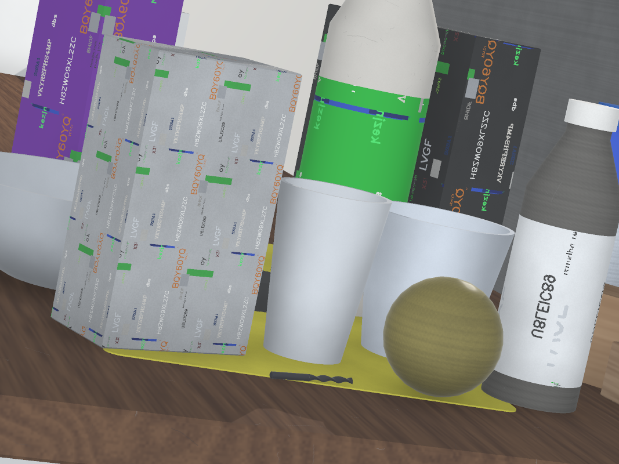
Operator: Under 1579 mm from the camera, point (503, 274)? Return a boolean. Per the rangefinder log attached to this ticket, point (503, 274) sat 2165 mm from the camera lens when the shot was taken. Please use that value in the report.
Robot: False.
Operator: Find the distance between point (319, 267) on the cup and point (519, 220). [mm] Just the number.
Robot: 120
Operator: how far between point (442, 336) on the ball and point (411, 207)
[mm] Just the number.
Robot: 184
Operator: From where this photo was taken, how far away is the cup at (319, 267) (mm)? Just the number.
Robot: 1008
